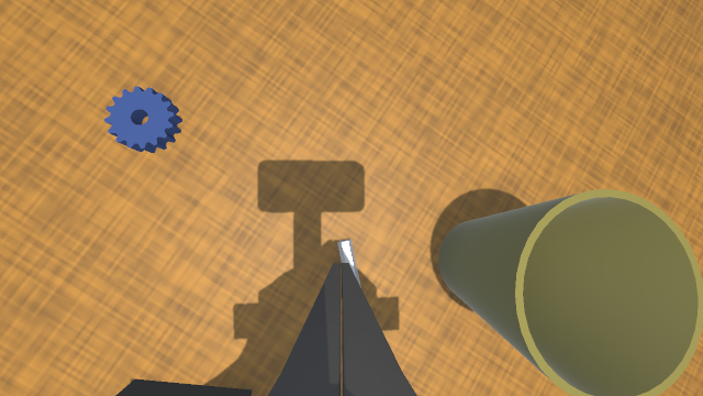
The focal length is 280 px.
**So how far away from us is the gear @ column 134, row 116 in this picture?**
Roughly 0.167 meters from the viewpoint.

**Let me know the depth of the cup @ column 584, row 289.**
0.145 meters from the camera.

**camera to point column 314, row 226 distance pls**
Approximately 0.182 meters.

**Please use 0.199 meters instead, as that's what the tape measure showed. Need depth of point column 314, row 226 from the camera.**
0.199 meters, going by the figure you gave.

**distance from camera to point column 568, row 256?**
The camera is 0.169 meters from point column 568, row 256.

